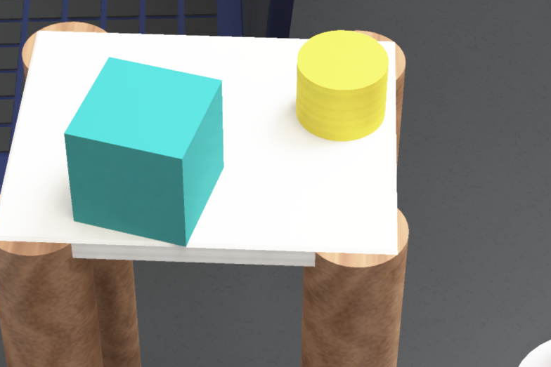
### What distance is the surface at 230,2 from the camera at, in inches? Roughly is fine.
33 inches

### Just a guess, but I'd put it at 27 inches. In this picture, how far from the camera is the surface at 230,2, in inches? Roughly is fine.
33 inches

